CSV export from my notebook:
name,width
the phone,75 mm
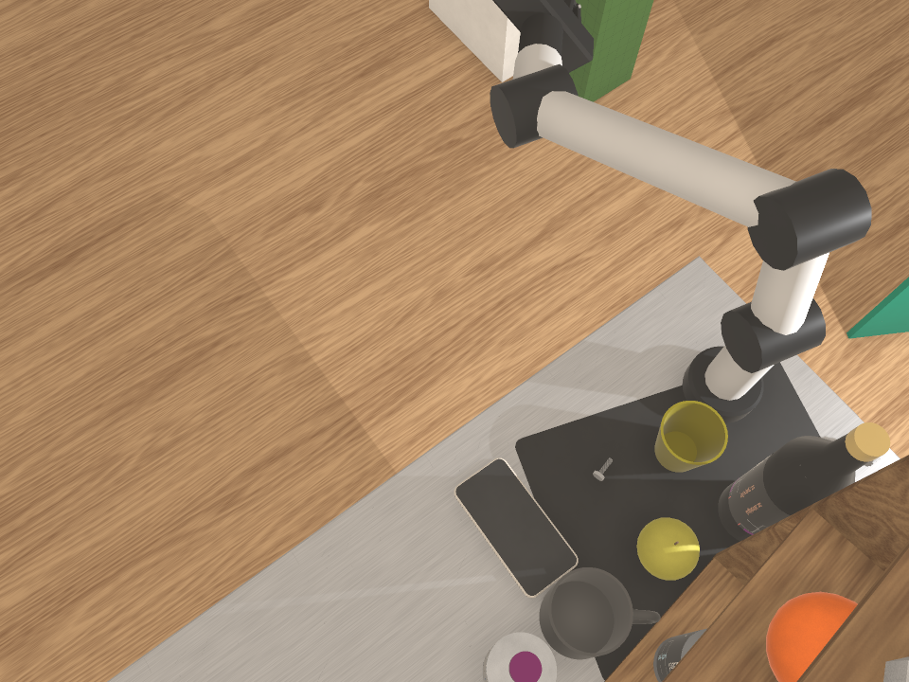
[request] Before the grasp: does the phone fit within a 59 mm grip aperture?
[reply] no
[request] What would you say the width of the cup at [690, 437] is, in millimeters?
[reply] 84
